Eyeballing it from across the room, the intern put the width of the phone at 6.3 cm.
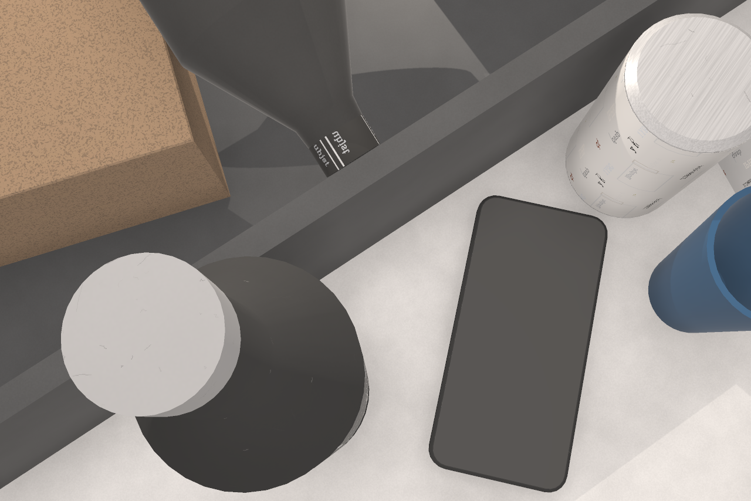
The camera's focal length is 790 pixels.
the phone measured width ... 7.5 cm
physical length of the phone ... 15.4 cm
